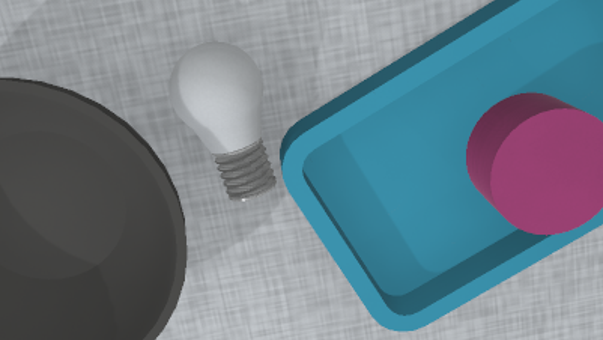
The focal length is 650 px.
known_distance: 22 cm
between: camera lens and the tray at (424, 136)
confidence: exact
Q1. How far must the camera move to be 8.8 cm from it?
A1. 13.2 cm

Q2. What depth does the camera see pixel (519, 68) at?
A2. 21.5 cm

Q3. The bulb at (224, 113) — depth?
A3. 18.7 cm

